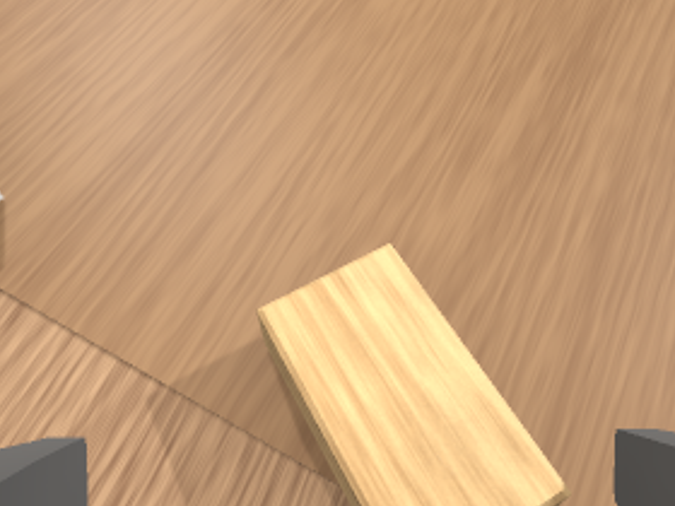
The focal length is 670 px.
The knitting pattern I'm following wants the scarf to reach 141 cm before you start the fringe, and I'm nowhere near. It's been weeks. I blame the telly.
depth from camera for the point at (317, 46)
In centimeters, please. 23.2 cm
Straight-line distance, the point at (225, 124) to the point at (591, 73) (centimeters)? 12.2 cm
